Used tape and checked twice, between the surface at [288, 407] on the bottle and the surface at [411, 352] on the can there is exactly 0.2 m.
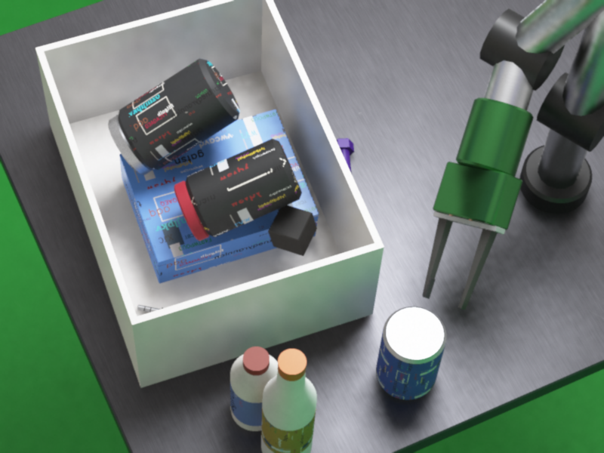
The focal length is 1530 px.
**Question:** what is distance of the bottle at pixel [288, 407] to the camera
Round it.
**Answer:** 1.9 m.

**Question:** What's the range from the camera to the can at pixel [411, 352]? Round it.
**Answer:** The depth is 2 m.

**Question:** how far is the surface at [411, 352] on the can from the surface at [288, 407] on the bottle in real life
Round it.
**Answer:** 0.2 m, as you mentioned.

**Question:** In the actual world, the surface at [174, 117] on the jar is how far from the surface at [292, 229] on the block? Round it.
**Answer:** Straight line: 0.2 m.

